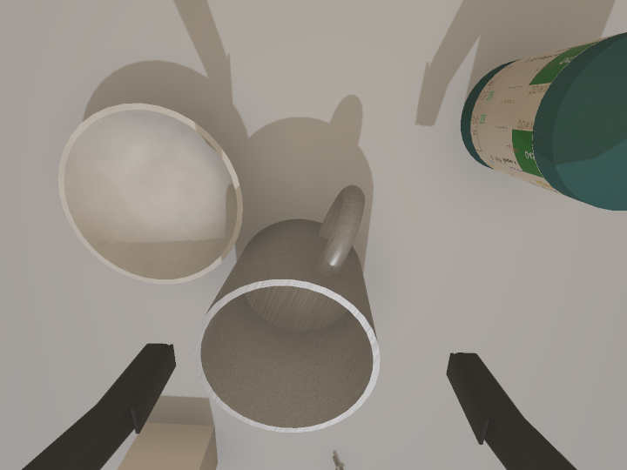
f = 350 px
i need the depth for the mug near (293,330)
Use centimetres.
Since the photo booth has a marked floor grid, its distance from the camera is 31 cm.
31 cm
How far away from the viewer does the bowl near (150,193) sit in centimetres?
27.3 cm
